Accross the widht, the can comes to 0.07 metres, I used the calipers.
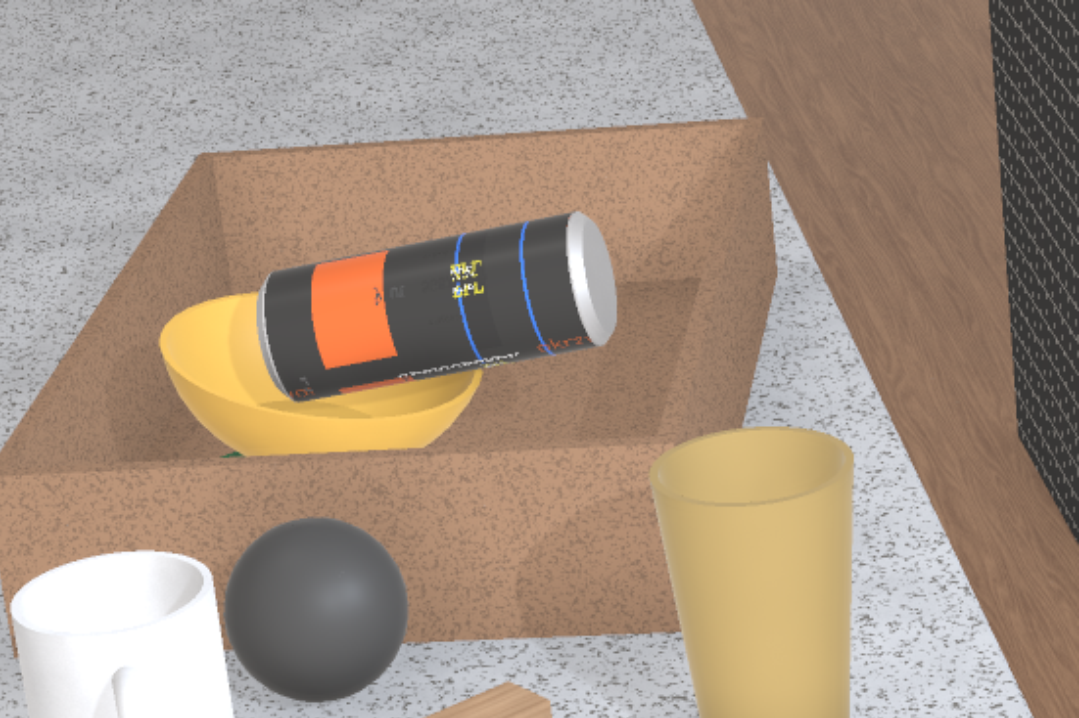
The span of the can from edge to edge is 0.07 metres.
